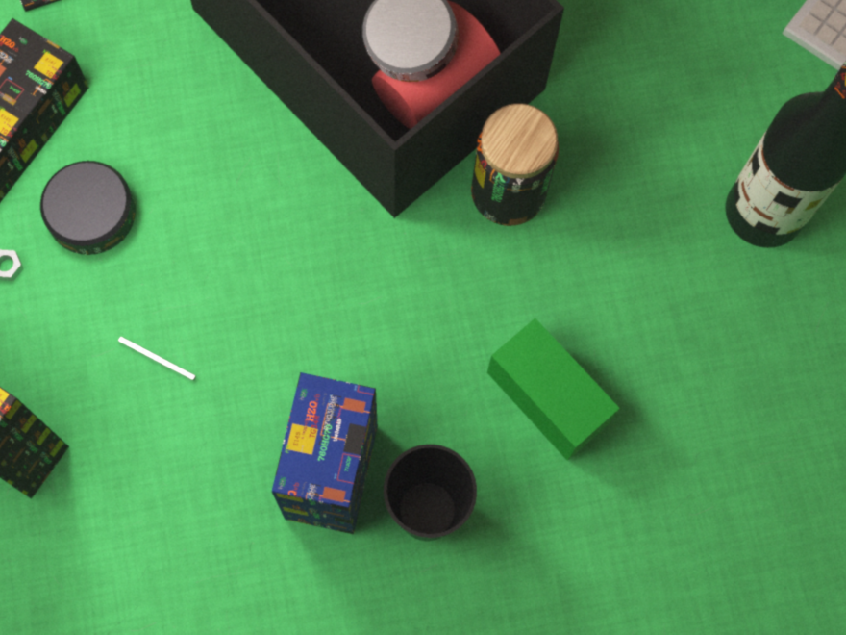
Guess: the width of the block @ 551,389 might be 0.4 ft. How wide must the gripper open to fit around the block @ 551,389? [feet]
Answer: 0.2 ft
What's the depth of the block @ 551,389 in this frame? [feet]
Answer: 4.2 ft
